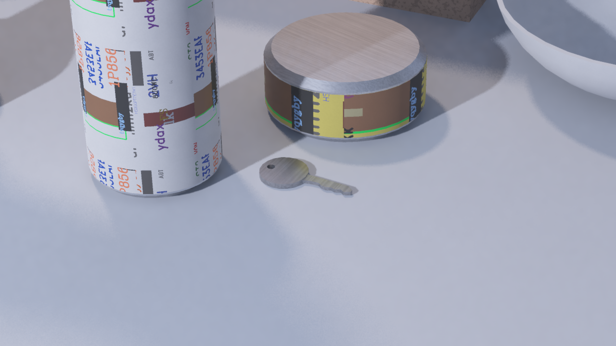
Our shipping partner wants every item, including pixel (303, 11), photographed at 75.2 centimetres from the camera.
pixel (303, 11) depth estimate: 83.6 centimetres.
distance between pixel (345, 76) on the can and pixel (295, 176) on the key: 5.8 centimetres.
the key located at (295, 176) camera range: 68.1 centimetres.
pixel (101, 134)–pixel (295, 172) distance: 9.6 centimetres.
